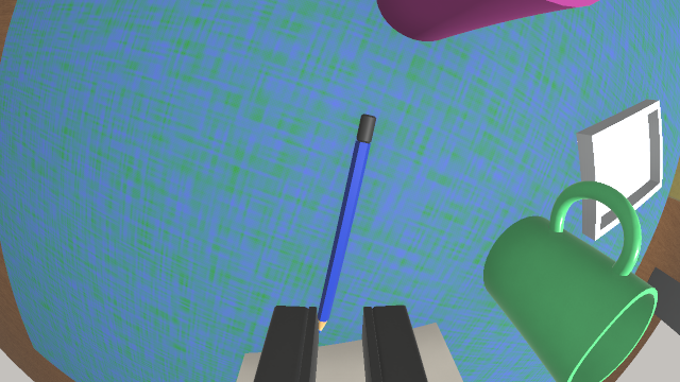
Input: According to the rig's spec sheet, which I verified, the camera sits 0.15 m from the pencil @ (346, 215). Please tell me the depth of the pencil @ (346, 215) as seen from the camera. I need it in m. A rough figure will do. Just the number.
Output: 0.15
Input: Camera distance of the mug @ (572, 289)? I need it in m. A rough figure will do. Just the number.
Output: 0.1
